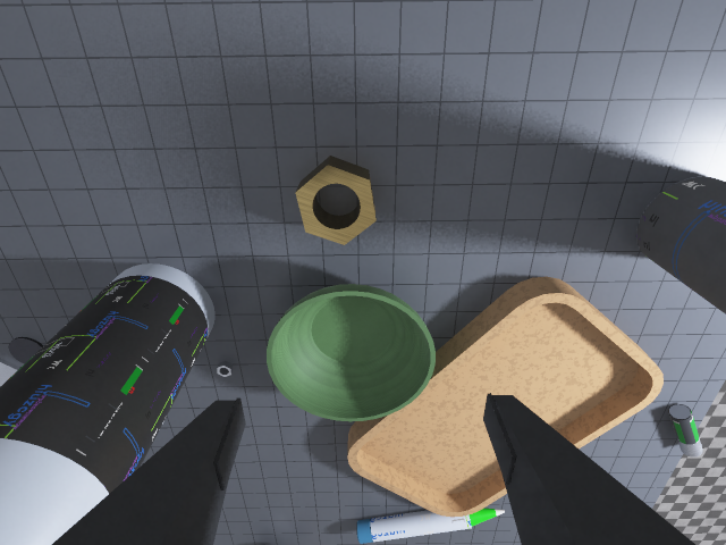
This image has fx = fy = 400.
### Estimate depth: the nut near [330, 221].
22.4cm

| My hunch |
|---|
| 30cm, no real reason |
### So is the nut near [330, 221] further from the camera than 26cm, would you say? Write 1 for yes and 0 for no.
0

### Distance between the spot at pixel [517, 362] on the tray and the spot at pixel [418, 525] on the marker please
18.9cm

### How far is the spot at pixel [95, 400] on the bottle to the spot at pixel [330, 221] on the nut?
13.4cm

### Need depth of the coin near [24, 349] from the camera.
27.8cm

